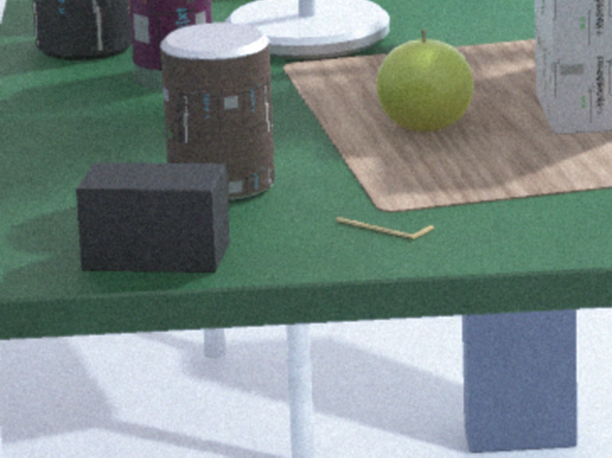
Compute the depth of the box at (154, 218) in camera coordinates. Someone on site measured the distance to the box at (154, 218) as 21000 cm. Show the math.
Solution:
21000 cm can't be right, so I'll go by the picture.
Real size ≈ 9.7 cm
Edge pixels: (77, 216), (228, 218)
Apparent size = √((228 − 77)² + (218 − 216)²) = 151 px
Focal length ≈ 2970 px
Distance from the camera = focal length × real size ÷ apparent size = 2970 × 9.7 ÷ 151 = 190.8 cm
